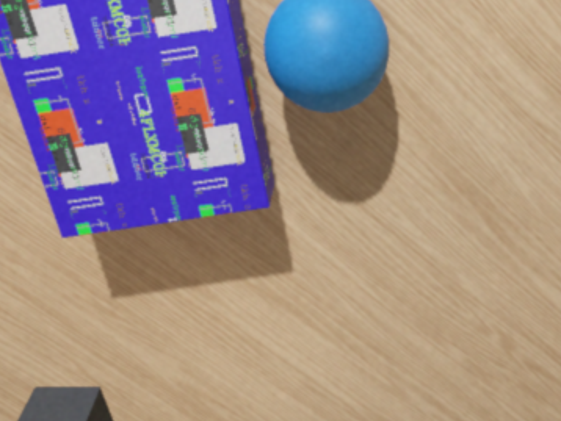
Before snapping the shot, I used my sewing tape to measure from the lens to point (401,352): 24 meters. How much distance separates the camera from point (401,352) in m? It looks closer to 0.425 meters, so I'd double-check that 24 meters.
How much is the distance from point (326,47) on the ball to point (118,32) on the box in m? Straight line: 0.106 meters.
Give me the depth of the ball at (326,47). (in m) Close to 0.29 meters.
